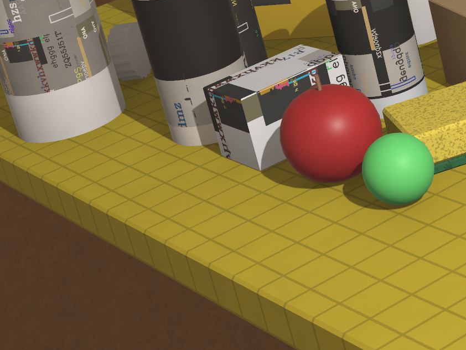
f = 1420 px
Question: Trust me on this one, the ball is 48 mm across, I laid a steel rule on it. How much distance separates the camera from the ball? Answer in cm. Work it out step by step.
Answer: True size = 4.8 cm (your figure)
Endpoints: (362, 169), (434, 169)
Apparent size = 434 - 362 = 72 px
Distance from the camera = focal length * true size / apparent size = 1420 * 4.8 / 72 = 94.7 cm
